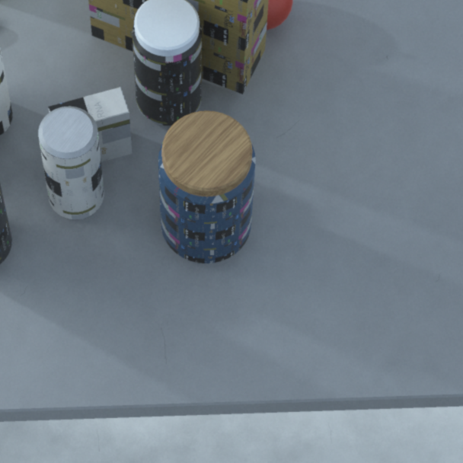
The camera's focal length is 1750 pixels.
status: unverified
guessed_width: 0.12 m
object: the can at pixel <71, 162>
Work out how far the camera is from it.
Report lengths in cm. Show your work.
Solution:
Physical size: about 5.1 cm
Edge pixels: (43, 167), (99, 158)
Size in the image = sqrt((99 - 43)^2 + (167 - 158)^2) = 57 px
Distance from the camera = focal length * physical size / size in the image = 1750 * 5.1 / 57 = 156.6 cm
